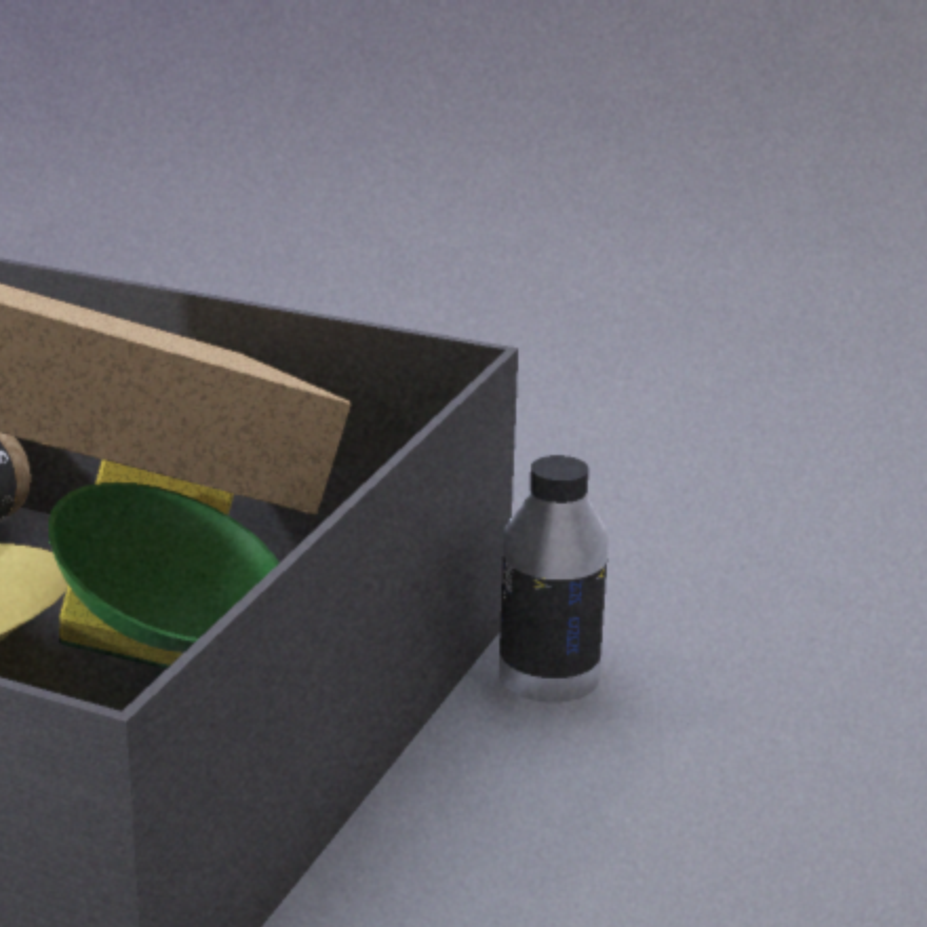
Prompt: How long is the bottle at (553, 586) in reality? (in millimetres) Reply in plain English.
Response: The overall length of the bottle at (553, 586) works out to 132 millimetres.

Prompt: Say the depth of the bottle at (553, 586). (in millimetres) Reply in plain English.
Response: The distance between the lens and the bottle at (553, 586) is 1013 millimetres.

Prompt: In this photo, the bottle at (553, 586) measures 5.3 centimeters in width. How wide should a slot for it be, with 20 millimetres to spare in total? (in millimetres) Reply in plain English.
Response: That comes to 73 millimetres.

